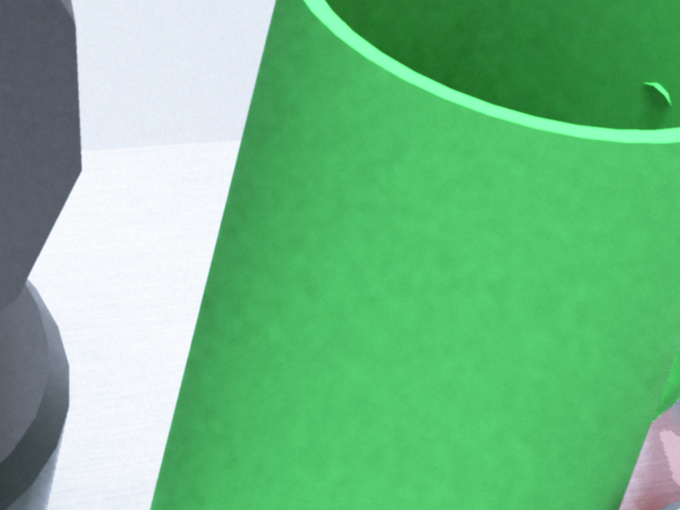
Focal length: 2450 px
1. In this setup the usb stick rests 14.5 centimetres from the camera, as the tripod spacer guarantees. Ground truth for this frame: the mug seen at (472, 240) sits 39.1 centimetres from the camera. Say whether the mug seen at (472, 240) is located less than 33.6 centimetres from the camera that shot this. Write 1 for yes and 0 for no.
0
